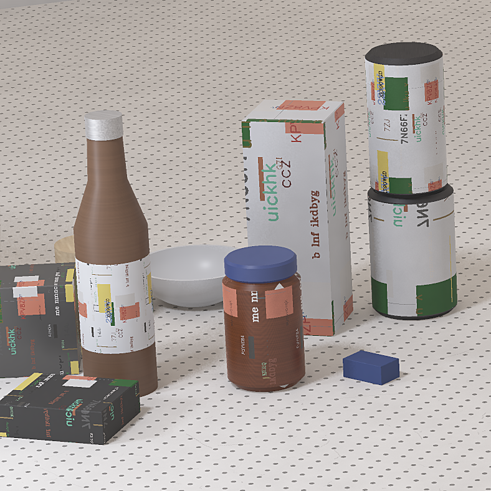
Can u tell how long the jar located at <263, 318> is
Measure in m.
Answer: 0.12
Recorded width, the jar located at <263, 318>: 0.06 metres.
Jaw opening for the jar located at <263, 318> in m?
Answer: 0.06
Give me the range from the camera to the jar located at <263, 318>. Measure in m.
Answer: 2.58
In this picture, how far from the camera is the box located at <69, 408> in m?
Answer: 2.51
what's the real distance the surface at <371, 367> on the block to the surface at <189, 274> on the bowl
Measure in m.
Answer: 0.31
